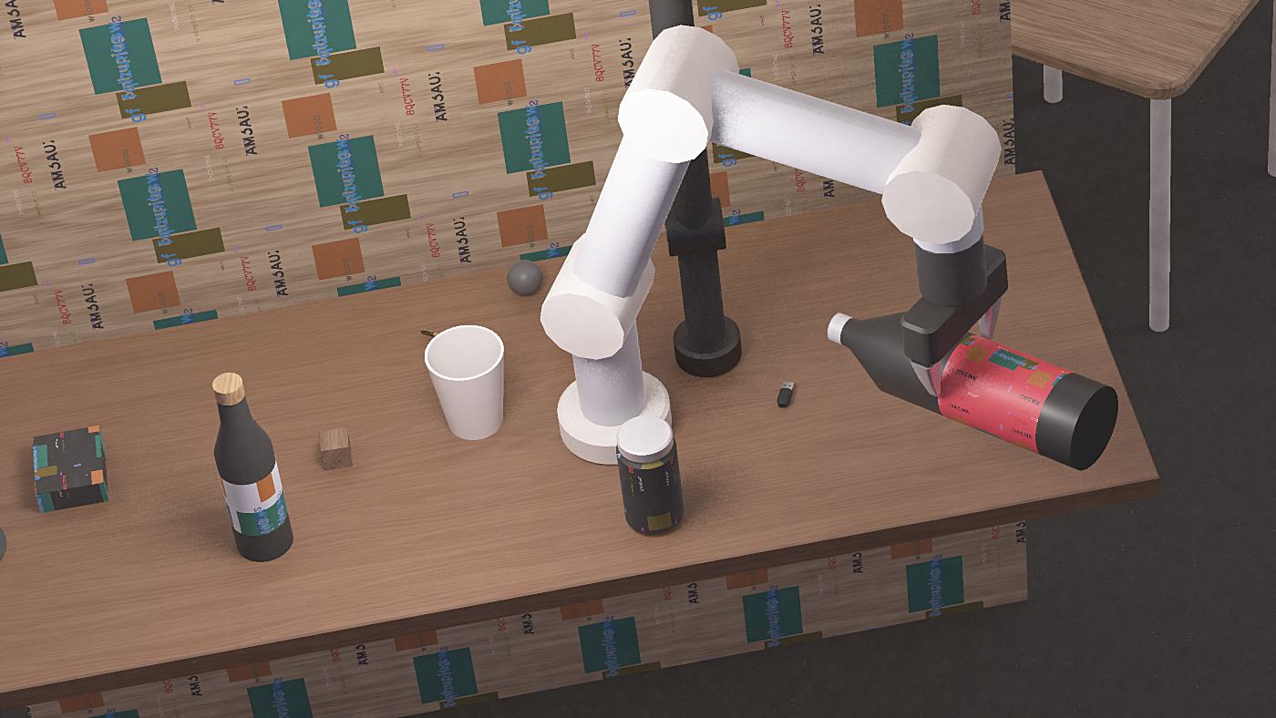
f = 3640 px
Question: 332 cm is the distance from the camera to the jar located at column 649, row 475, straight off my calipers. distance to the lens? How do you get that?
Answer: Distance from the camera = 332.0 cm (your figure)
Answer: 332.0 cm
